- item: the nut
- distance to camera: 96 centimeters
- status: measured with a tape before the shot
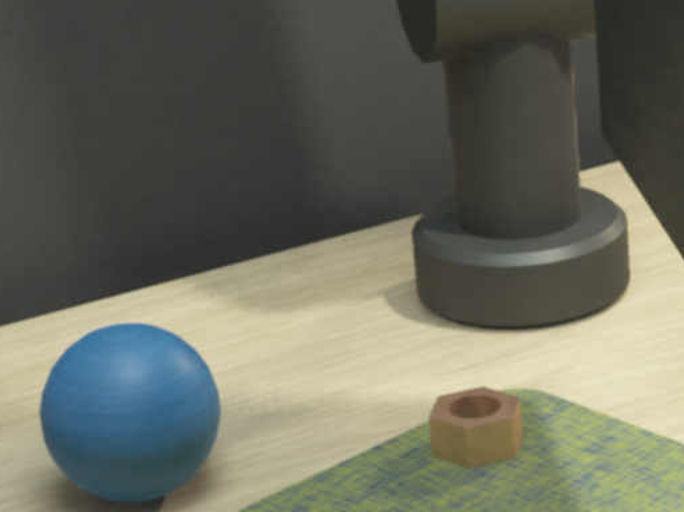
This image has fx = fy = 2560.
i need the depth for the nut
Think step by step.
Distance from the camera ≈ 96.0 cm (as stated)
There's nothing to calculate: the depth is 96.0 cm.
